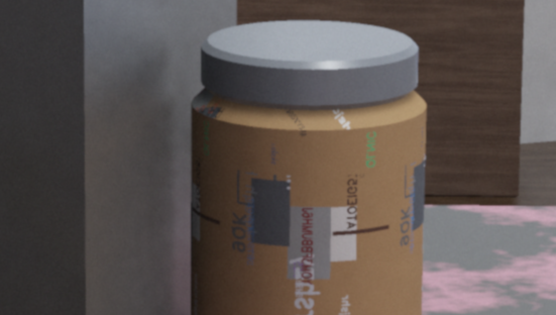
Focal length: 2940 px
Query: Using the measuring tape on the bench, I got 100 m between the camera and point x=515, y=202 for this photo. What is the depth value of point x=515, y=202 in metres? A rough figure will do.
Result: Roughly 3.87 m. The 100 m figure must have the wrong number or unit.
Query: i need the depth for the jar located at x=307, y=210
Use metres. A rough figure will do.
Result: 0.89 m.
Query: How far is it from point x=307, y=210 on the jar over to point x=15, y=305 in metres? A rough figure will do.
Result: 0.19 m.
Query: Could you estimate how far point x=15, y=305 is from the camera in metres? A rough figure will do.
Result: 0.72 m.
